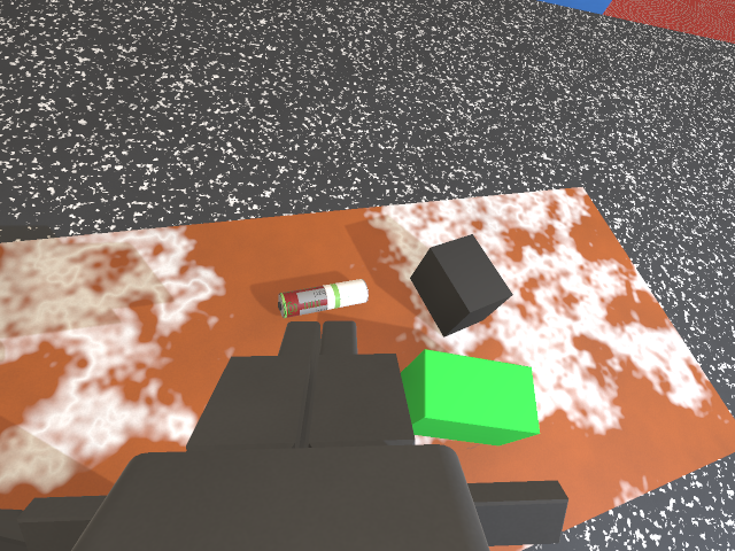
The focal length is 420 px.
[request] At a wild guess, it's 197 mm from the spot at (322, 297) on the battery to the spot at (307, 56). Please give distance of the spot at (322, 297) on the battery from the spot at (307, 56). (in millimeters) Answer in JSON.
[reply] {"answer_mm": 238}
